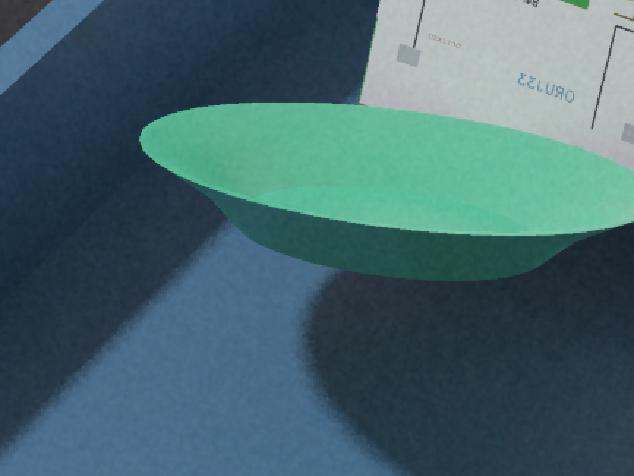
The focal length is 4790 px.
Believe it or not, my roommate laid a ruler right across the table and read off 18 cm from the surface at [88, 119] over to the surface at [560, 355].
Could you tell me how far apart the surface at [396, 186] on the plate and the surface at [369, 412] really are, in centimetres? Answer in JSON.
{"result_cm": 8}

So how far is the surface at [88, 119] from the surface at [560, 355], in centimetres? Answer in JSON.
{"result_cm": 18}

